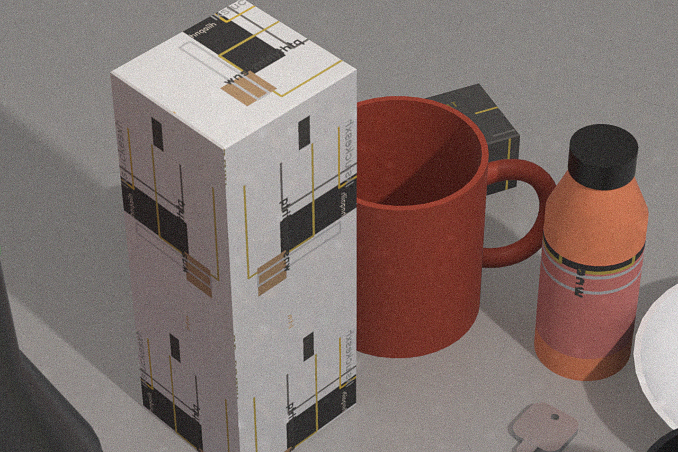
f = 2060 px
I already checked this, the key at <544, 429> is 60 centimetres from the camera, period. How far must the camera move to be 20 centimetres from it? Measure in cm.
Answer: That would be 40 centimetres.
